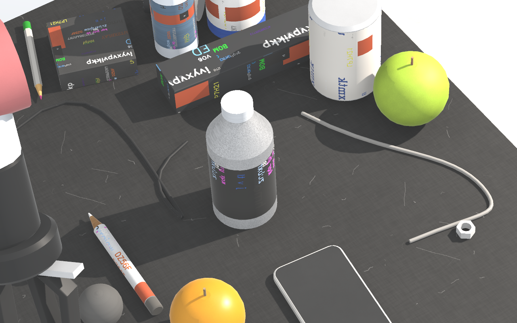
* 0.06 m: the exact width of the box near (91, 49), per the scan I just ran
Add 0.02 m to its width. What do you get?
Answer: 0.08 m
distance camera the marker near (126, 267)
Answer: around 1.2 m
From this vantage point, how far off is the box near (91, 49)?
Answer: around 1.32 m
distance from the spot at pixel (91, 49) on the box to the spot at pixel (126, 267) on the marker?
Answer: around 0.21 m
